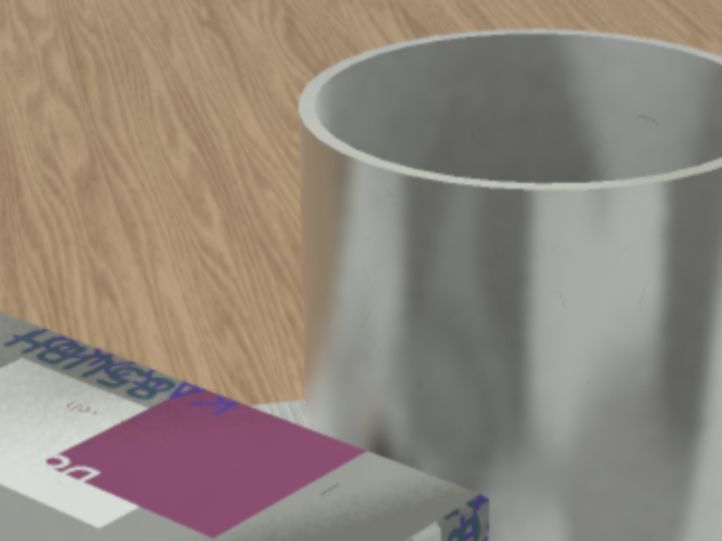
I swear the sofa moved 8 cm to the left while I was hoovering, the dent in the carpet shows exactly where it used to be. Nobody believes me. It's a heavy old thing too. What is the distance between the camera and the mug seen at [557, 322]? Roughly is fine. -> 40 cm.
